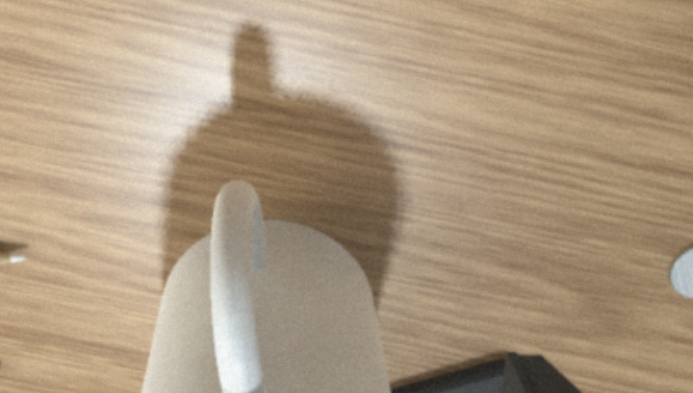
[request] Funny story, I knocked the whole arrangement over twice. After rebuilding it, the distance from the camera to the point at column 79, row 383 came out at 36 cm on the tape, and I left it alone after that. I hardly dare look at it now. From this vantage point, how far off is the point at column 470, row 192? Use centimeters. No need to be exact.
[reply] about 34 cm
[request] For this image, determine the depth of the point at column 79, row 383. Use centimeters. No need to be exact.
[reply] 36 cm
